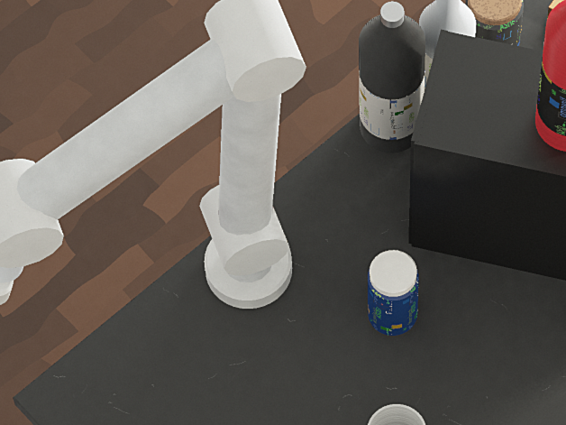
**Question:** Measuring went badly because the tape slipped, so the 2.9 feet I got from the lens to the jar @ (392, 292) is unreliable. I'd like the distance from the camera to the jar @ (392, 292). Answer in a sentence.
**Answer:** The camera sees the jar @ (392, 292) at a depth of 10.9 feet.

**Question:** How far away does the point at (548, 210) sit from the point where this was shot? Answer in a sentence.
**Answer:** The camera is separated from the point at (548, 210) by 10.8 feet.

